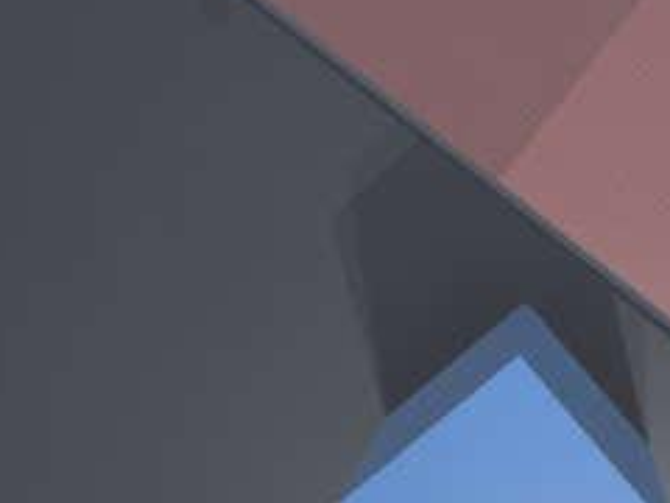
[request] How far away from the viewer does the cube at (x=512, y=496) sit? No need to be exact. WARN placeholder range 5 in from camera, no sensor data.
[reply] 7 in
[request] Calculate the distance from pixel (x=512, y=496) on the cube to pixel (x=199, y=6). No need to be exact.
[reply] 6 in
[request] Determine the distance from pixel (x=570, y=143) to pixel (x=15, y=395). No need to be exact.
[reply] 37 in
